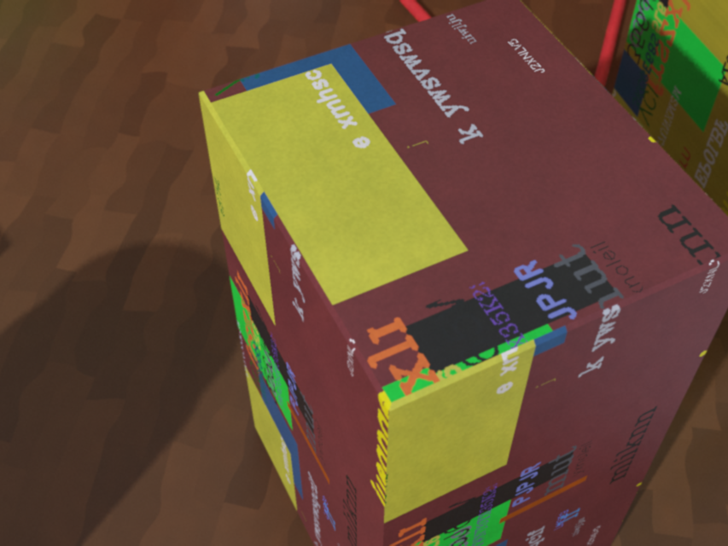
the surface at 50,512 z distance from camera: 27.6 cm
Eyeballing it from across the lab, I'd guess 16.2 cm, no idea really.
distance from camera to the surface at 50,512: 27.6 cm
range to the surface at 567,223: 16.9 cm
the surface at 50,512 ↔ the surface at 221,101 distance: 14.5 cm
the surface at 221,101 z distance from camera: 18.8 cm
